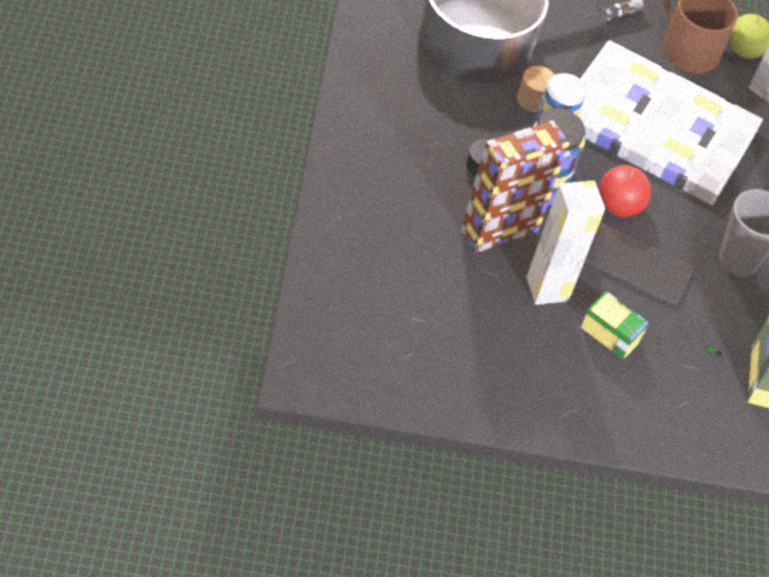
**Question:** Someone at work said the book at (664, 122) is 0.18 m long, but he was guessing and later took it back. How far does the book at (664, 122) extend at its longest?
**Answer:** Approximately 0.25 m.

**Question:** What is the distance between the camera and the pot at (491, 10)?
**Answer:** The pot at (491, 10) sits about 2.34 m away.

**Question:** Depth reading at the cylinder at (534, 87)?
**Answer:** About 2.2 m from the camera.

